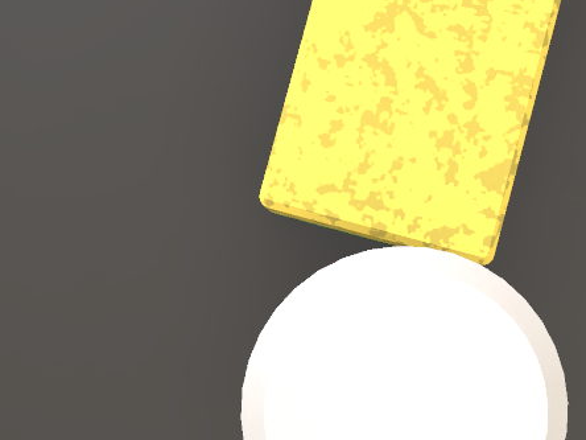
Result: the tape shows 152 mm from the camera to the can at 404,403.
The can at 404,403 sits 152 mm from the camera.
